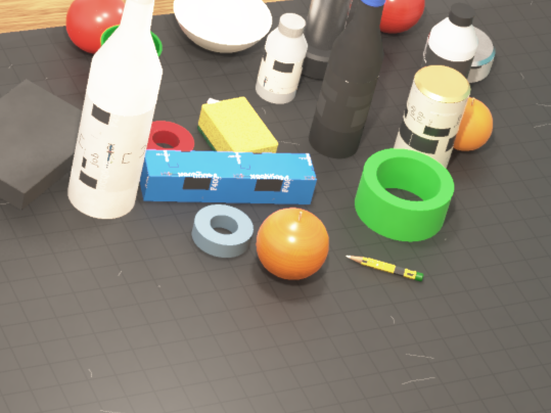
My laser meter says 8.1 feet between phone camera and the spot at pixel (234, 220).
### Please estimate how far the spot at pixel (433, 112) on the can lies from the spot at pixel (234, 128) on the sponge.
0.6 feet

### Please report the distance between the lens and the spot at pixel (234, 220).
The depth is 8.1 feet.

